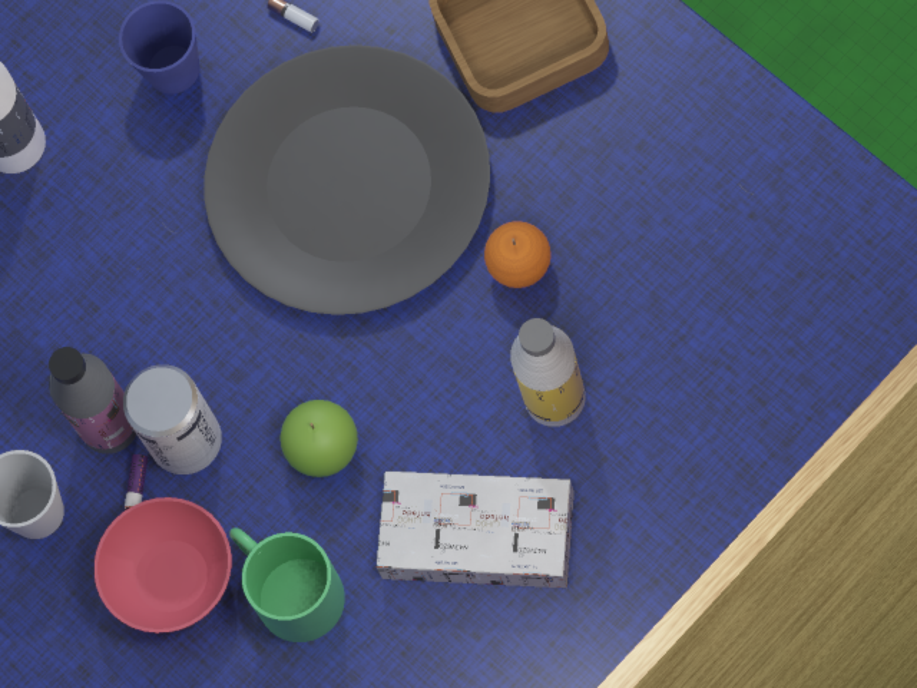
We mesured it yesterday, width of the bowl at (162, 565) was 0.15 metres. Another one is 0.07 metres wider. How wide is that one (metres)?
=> It works out to 0.22 metres.
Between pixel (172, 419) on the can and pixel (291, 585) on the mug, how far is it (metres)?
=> It comes to 0.24 metres.
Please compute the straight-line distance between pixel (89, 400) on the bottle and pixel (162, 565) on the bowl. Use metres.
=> I get 0.22 metres.
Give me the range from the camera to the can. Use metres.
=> Depth: 3.77 metres.
